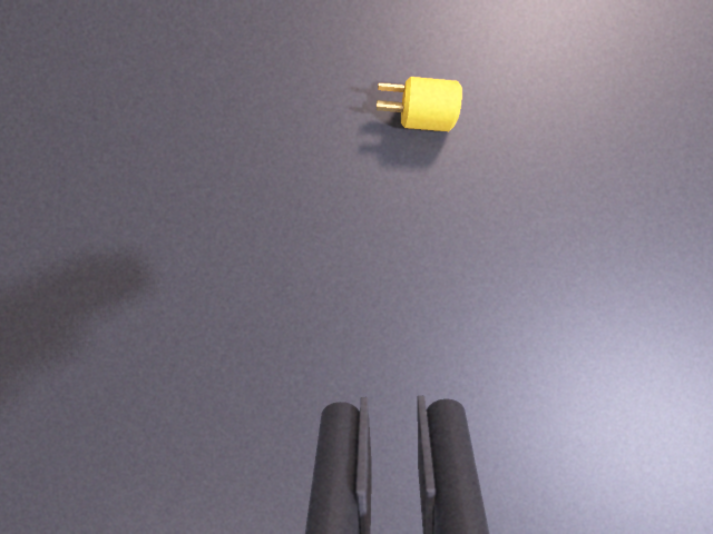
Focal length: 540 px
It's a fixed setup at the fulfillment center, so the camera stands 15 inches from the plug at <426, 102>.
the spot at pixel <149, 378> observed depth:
15.9 inches
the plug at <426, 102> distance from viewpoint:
15 inches
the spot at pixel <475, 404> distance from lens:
15.9 inches
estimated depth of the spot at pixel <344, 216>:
16.4 inches
